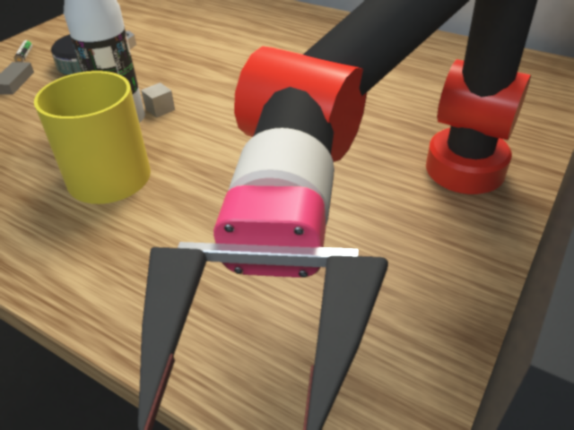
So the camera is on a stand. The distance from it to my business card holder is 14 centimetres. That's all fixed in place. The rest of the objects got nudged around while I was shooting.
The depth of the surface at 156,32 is 87 centimetres.
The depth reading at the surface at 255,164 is 27.4 centimetres.
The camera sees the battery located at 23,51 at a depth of 80.1 centimetres.
